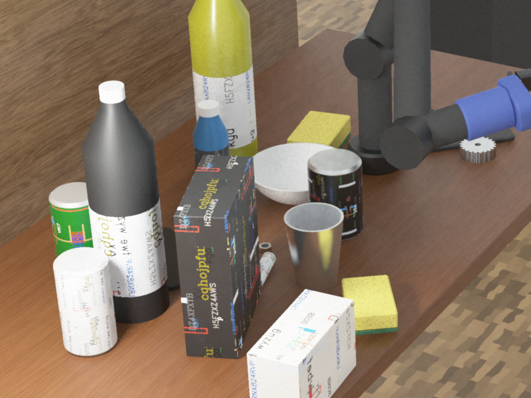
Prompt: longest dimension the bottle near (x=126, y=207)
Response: The true length of the bottle near (x=126, y=207), not its pixel size, is 32 centimeters.

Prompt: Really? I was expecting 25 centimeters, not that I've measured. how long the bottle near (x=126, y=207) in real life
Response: The true length of the bottle near (x=126, y=207), not its pixel size, is 32 centimeters.

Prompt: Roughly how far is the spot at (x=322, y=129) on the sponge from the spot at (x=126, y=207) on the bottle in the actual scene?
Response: Measured in 3D, the distance from the spot at (x=322, y=129) on the sponge to the spot at (x=126, y=207) on the bottle is 54 centimeters.

